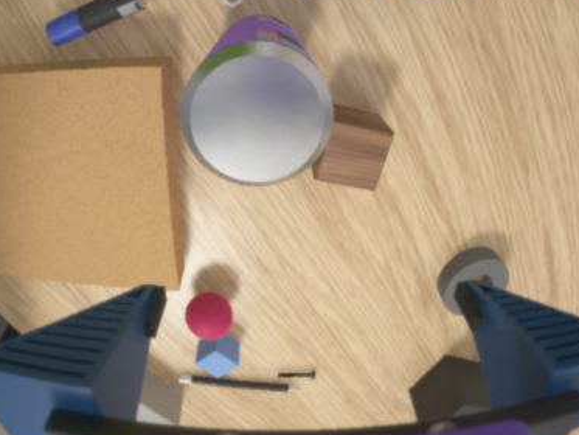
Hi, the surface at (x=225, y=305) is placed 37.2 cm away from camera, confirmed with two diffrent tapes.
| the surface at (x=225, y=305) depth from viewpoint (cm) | 37.2 |
